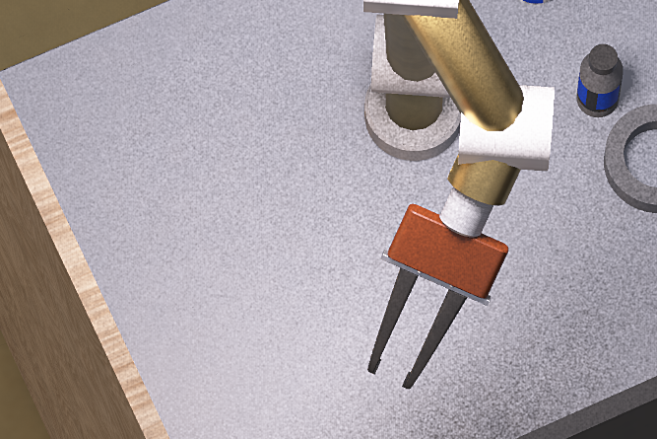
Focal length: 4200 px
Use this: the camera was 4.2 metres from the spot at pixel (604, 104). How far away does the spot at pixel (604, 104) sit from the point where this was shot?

4.2 metres

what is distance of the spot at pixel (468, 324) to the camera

4.15 metres

